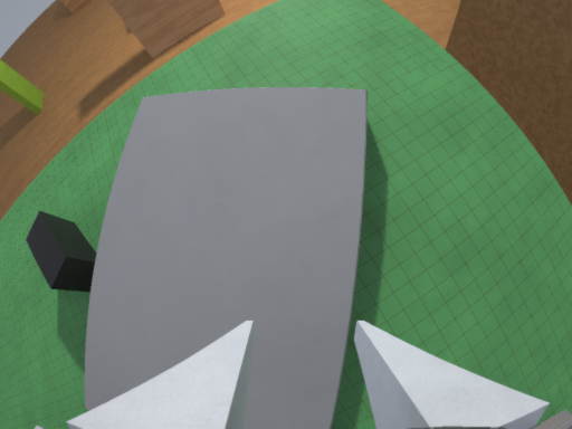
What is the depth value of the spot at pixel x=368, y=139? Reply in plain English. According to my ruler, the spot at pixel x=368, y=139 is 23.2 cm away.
23.2 cm, going by the figure you gave.
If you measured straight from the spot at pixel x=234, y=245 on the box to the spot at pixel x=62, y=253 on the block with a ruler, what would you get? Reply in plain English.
It comes to 16.3 cm.
